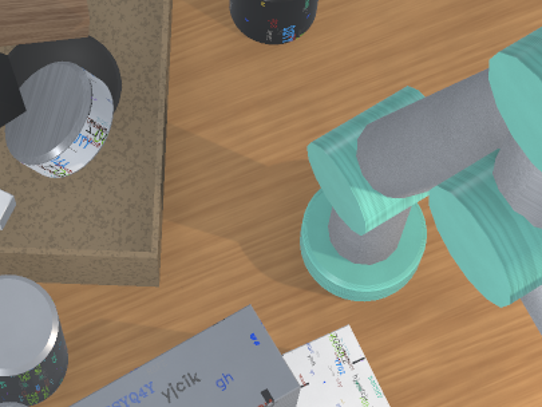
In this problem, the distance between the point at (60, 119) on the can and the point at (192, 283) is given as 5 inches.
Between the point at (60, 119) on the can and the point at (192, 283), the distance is 5 inches.
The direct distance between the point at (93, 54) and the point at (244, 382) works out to 14 inches.
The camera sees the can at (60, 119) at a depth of 40 inches.
